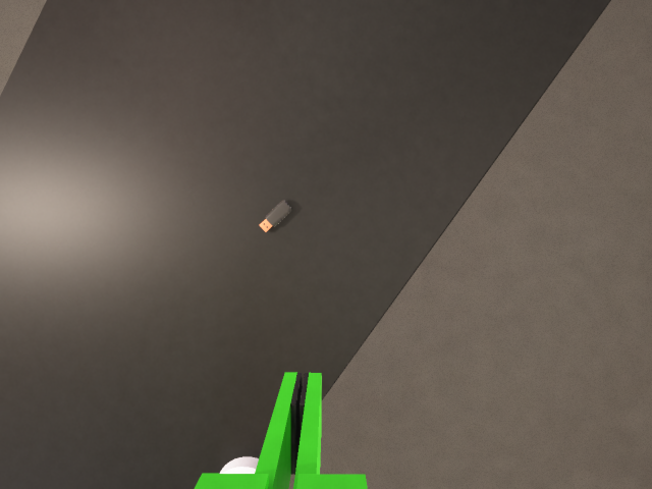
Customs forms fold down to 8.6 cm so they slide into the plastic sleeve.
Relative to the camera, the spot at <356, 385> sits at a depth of 113.3 cm.
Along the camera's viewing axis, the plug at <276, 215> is 38.6 cm out.
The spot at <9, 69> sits 111.4 cm from the camera.
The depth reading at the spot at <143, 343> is 42.6 cm.
